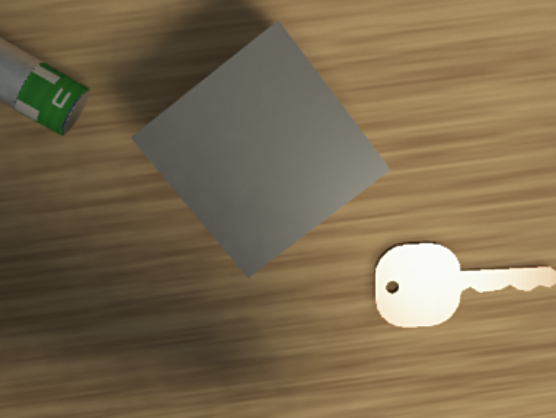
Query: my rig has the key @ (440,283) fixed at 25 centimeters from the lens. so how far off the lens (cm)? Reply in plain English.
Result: Seen from the camera, the key @ (440,283) lies at a depth of 25 centimeters.
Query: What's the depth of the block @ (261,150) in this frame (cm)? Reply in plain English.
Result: In camera coordinates, the block @ (261,150) has a depth of 19.6 centimeters.
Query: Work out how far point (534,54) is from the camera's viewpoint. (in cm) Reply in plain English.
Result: Relative to the camera, point (534,54) sits at a depth of 23.9 centimeters.
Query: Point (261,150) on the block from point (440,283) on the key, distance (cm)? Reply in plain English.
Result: Measured in 3D, the distance from point (261,150) on the block to point (440,283) on the key is 9 centimeters.
